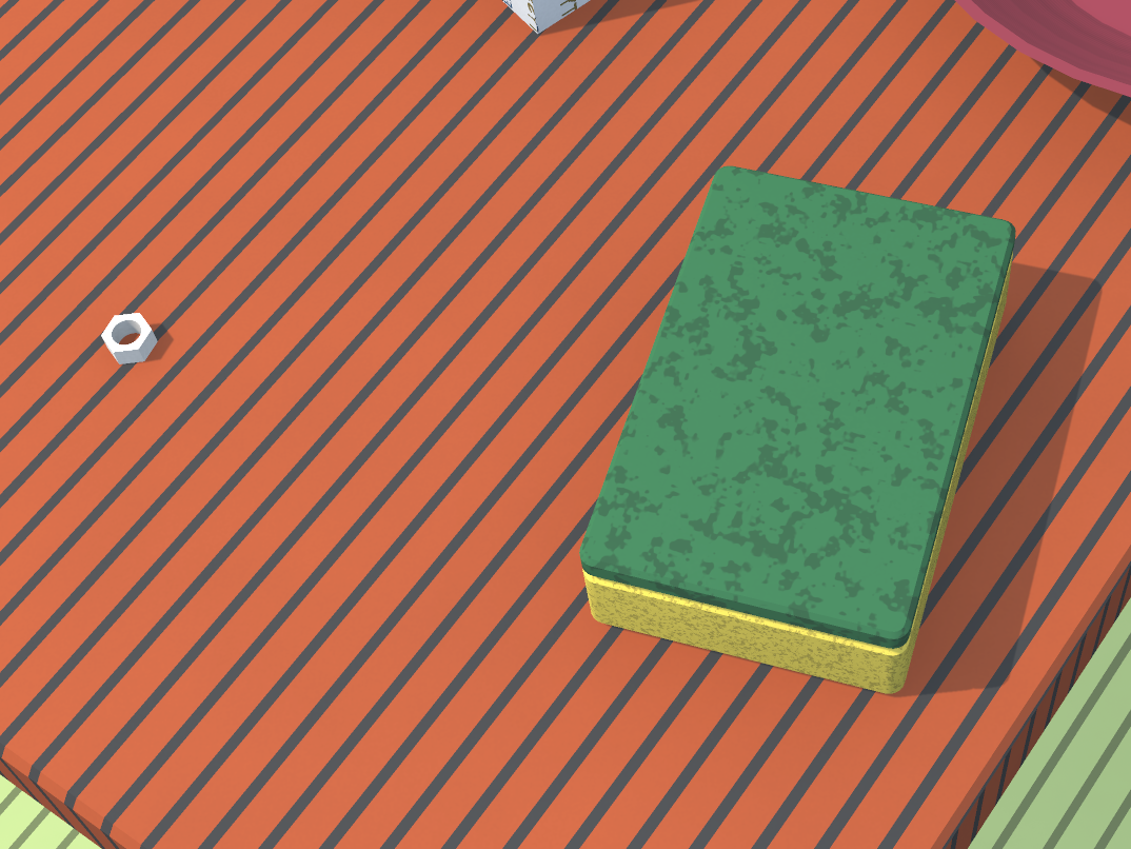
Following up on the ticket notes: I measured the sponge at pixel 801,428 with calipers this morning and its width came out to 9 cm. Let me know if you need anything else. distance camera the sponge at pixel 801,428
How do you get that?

Real size ≈ 9.0 cm, as given
Edge pixels: (641, 378), (963, 464)
Apparent size = √((963 - 641)² + (464 - 378)²) = 333 px
Focal length ≈ 2090 px
Distance from the camera = focal length · real size / apparent size = 2090 · 9.0 / 333 = 56.5 cm
